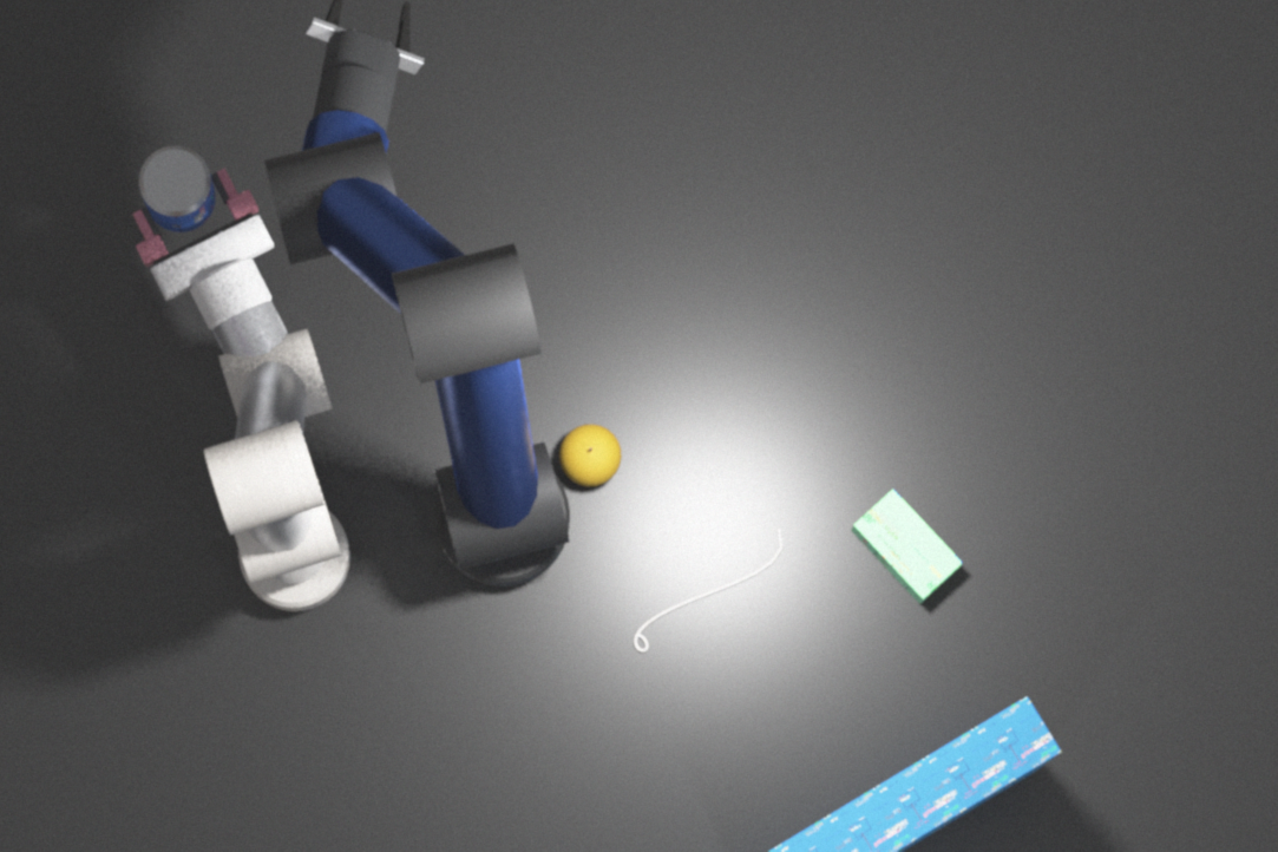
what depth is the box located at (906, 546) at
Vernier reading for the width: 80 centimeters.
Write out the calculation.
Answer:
80 centimeters can't be right, so I'll go by the picture.
Real size ≈ 5.5 cm
Edges: (885, 565), (927, 526)
Apparent size = √((927 − 885)² + (565 − 526)²) = 57 px
Focal length ≈ 3960 px
Depth = focal length × real size ÷ apparent size = 3960 × 5.5 ÷ 57 = 382.1 cm
